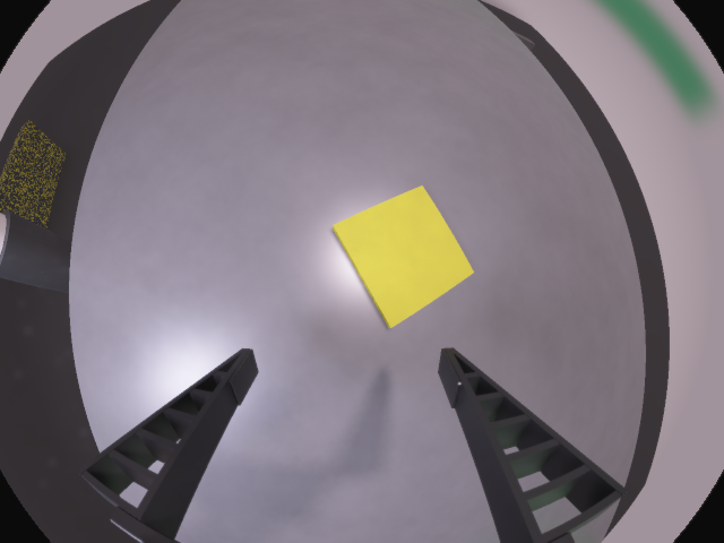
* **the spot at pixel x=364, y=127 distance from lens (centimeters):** 20
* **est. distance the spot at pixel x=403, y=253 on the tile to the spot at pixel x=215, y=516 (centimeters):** 26
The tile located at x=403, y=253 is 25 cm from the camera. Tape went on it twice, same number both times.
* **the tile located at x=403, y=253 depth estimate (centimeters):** 25
